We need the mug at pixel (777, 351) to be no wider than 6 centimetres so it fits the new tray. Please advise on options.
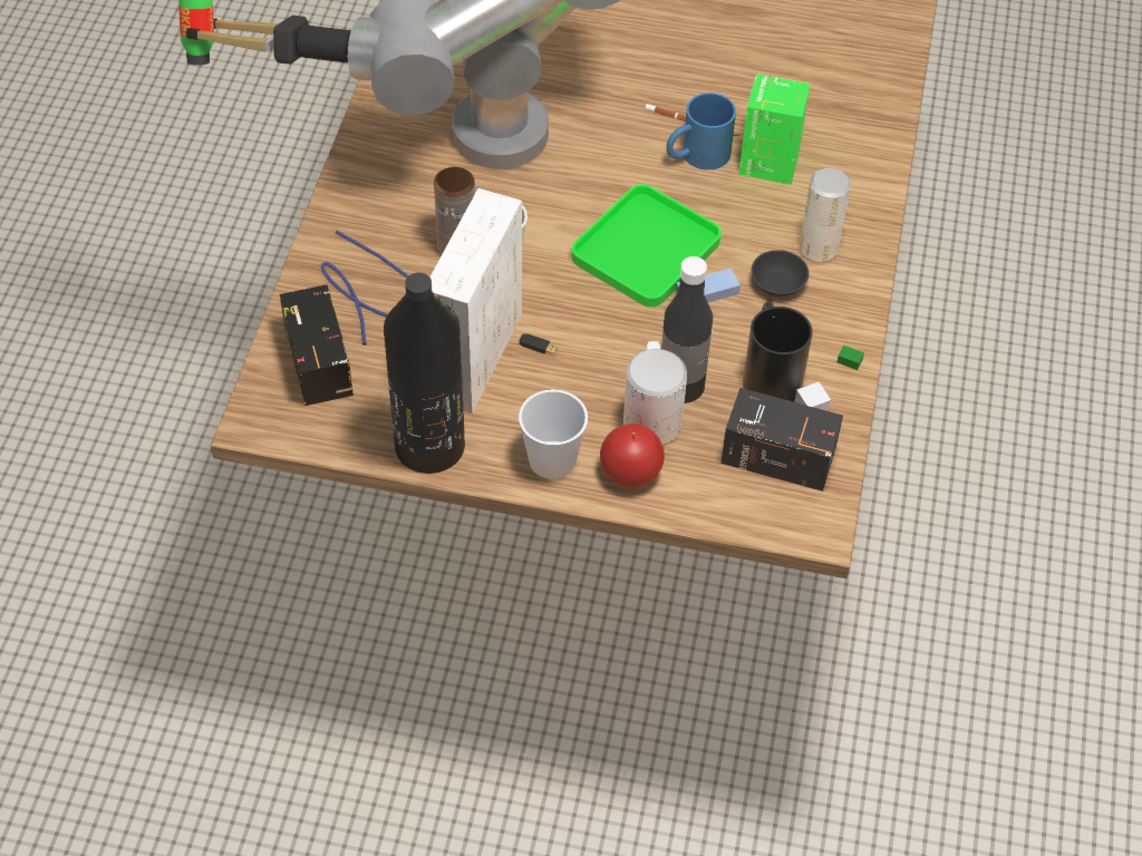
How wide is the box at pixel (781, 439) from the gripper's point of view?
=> Around 13 centimetres across.
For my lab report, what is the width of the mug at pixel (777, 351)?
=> 7 centimetres wide.
